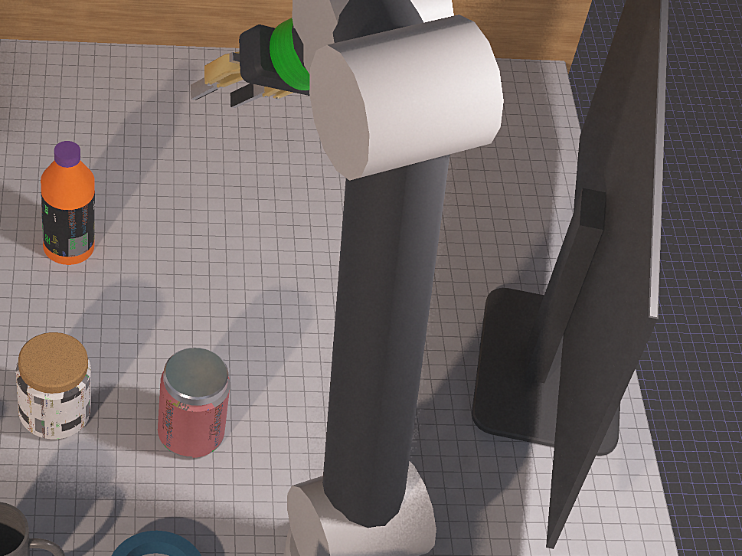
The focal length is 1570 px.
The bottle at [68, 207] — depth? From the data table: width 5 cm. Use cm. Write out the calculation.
Actual span ≈ 5.0 cm, as given
Edge pixels: (41, 202), (94, 202)
Apparent span = 94 - 41 = 53 px
Distance from the camera = focal length * actual span / apparent span = 1570 * 5.0 / 53 = 148.1 cm
